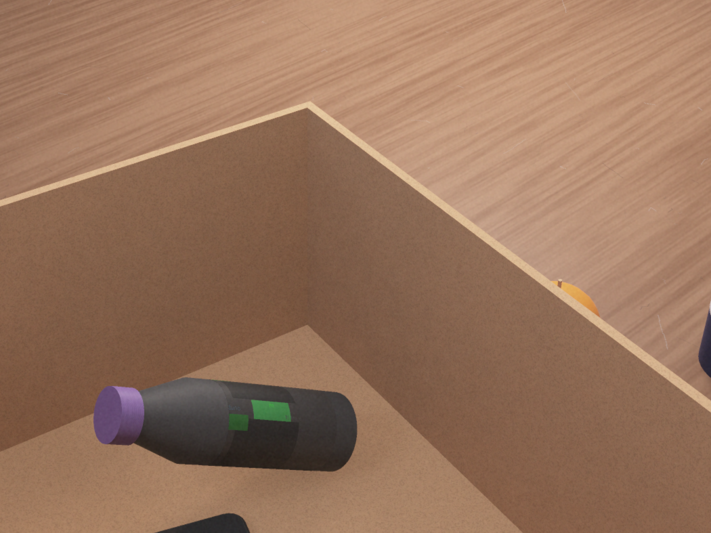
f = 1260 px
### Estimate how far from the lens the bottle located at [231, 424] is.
About 67 cm.

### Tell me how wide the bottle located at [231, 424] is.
About 4.6 cm.

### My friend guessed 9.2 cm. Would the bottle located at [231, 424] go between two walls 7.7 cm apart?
Yes.

